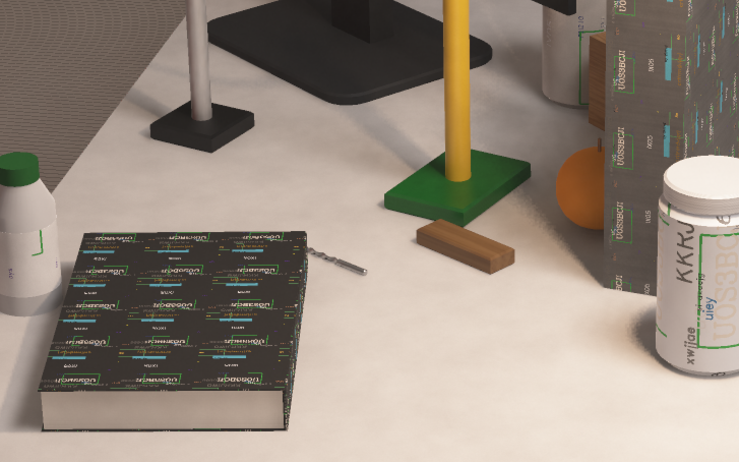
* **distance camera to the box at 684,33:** 188 cm
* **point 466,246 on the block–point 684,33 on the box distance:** 25 cm
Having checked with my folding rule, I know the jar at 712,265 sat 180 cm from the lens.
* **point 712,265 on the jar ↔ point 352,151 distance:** 45 cm
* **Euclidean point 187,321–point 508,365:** 21 cm
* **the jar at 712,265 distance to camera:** 180 cm
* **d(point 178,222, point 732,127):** 41 cm
